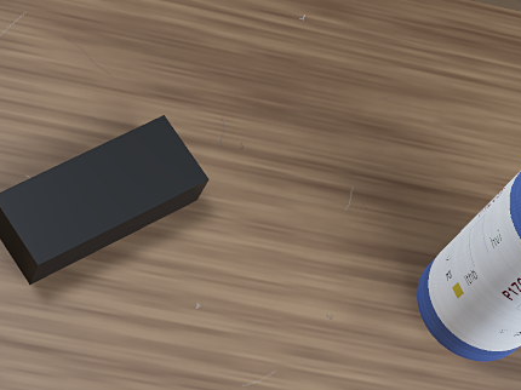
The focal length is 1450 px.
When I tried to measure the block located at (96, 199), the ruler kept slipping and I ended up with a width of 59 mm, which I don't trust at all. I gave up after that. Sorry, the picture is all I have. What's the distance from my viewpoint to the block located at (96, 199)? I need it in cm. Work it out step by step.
Actual span ≈ 4.7 cm
Edge pixels: (76, 156), (118, 240)
Span in the image = √((118 - 76)² + (240 - 156)²) = 94 px
Distance from the camera = focal length × actual span / span in the image = 1450 × 4.7 / 94 = 72.5 cm
